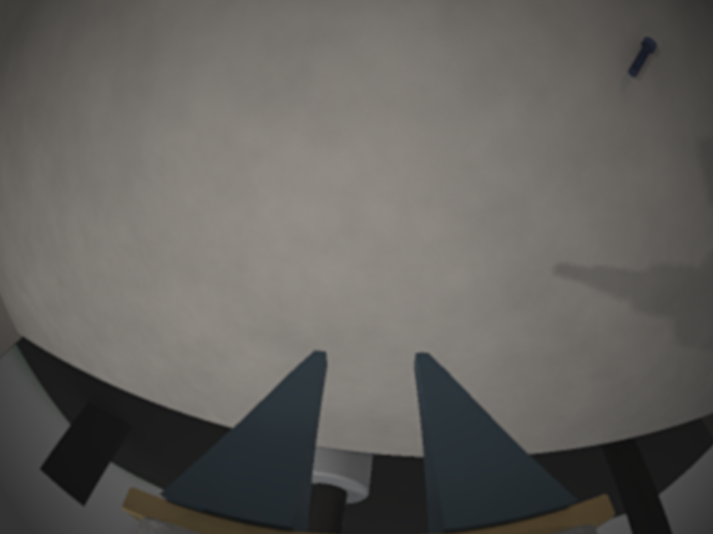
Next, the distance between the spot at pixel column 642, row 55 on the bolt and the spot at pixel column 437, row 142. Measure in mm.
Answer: 136 millimetres
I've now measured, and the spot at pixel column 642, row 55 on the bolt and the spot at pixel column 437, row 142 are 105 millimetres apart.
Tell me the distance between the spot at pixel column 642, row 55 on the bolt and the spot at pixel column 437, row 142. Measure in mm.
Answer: 105 millimetres
